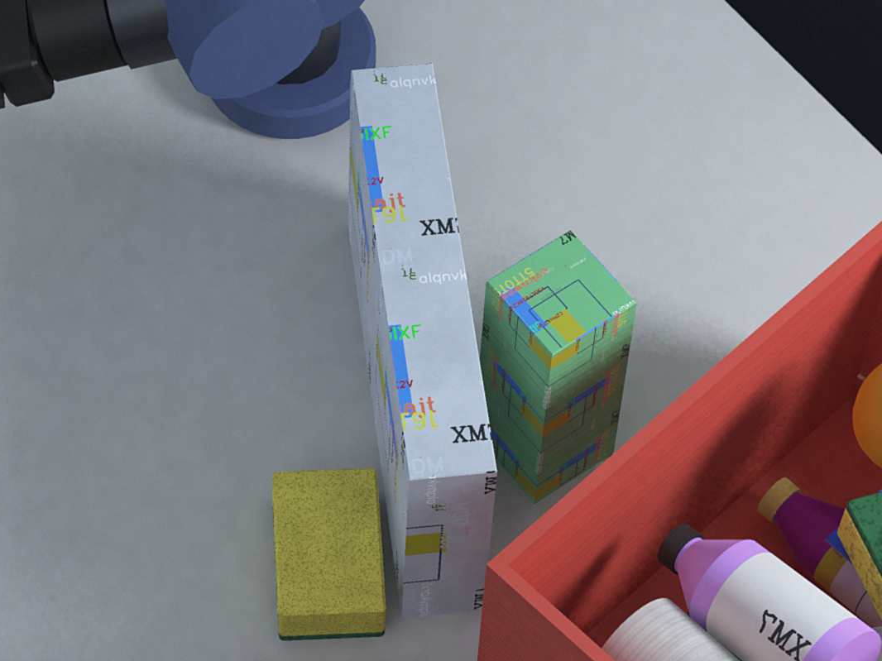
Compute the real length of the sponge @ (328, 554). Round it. 11 centimetres
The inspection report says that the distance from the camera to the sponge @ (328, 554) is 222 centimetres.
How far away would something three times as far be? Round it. 666 centimetres
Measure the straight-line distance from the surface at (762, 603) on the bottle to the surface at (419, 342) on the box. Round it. 28 centimetres
